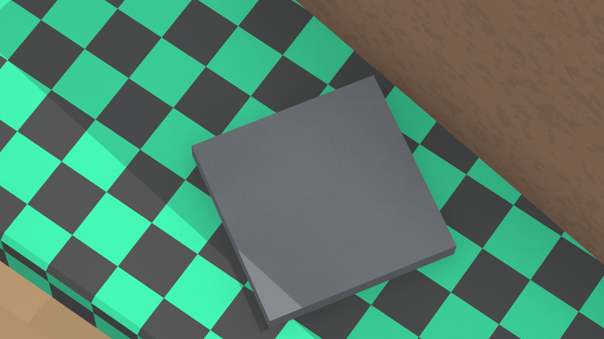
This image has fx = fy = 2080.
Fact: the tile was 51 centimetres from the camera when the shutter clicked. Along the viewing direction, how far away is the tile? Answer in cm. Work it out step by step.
Depth = 51.0 cm (as stated)
Answer: 51.0 cm
